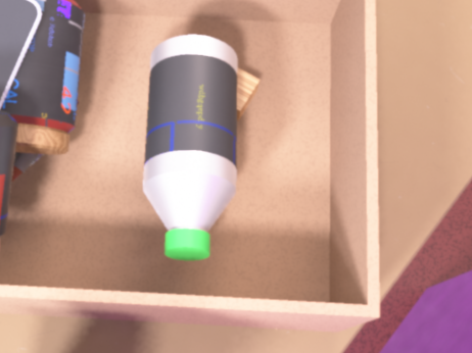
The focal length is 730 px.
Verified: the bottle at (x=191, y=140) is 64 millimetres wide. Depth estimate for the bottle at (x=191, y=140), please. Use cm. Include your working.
True size ≈ 6.4 cm (your figure)
Edge pixels: (145, 146), (236, 149)
Apparent size = √((236 - 145)² + (149 - 146)²) = 91 px
Depth = focal length · true size / apparent size = 730 · 6.4 / 91 = 51.3 cm
